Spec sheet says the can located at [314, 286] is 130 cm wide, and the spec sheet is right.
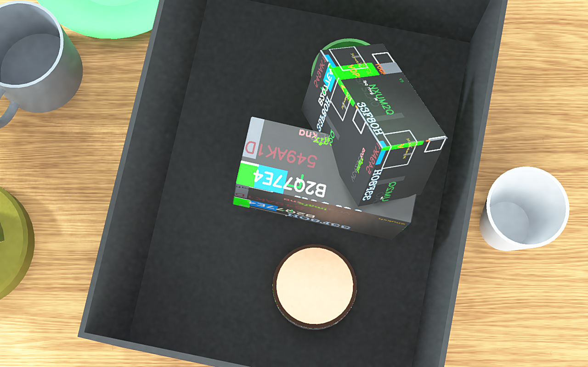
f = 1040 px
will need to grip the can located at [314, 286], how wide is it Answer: That 130 cm doesn't fit this picture. I'd estimate 8.4 cm.
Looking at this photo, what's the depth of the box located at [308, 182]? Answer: 93.7 cm
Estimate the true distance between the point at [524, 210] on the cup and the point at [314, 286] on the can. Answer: 23.9 cm
